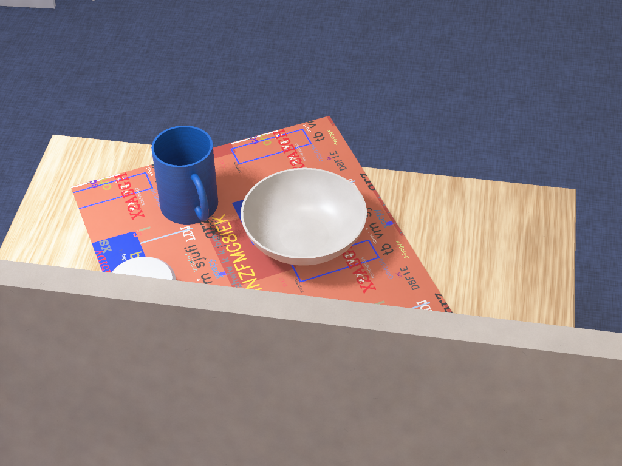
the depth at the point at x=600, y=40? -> 2.878 metres
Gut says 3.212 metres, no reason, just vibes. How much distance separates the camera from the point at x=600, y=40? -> 2.878 metres
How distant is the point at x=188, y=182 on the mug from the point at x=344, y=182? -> 0.207 metres
